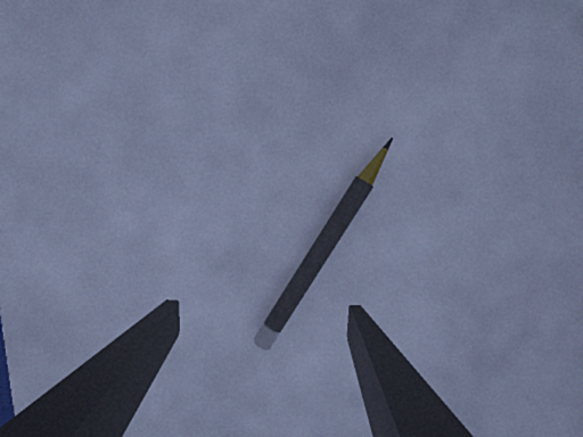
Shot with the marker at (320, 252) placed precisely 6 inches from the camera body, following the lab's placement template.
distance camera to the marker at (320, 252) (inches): 6
